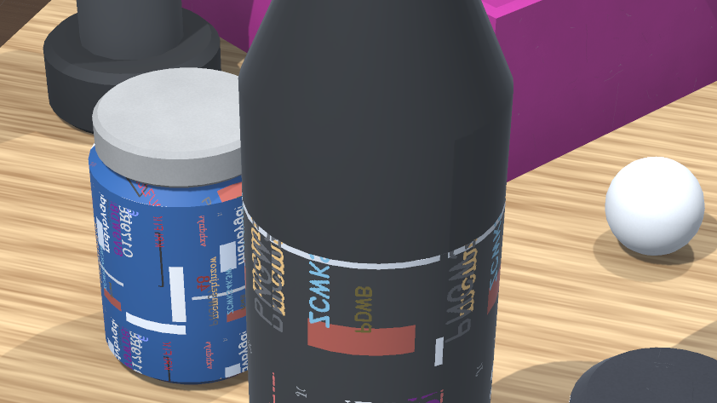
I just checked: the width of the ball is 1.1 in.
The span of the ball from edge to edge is 1.1 in.
